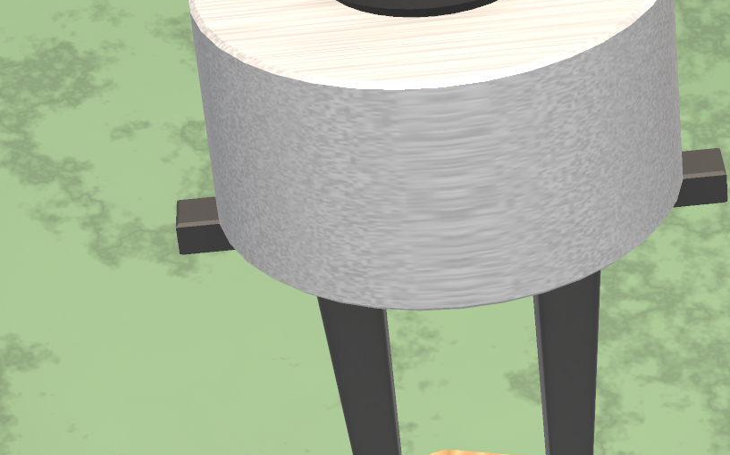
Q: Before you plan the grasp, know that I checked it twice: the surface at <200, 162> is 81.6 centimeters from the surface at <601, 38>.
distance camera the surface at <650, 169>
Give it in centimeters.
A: 60 centimeters
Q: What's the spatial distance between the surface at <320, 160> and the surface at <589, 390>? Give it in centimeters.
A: 9.2 centimeters
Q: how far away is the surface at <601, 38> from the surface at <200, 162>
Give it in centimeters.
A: 81.6 centimeters
